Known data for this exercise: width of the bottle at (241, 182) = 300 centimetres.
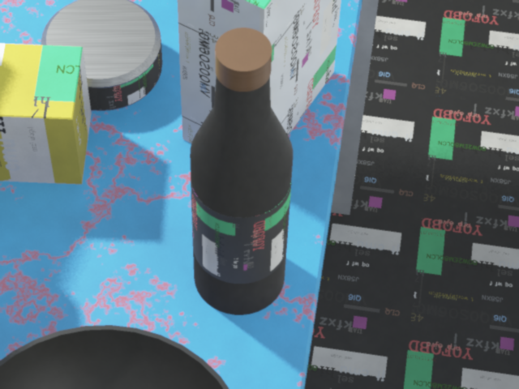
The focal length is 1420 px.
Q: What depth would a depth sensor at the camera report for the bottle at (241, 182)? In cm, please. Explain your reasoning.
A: 300 centimetres can't be right, so I'll go by the picture.
Physical span ≈ 5.8 cm
Edge pixels: (190, 171), (291, 171)
Span in the image = 291 − 190 = 101 px
Depth = focal length × physical span / span in the image = 1420 × 5.8 / 101 = 81.5 cm
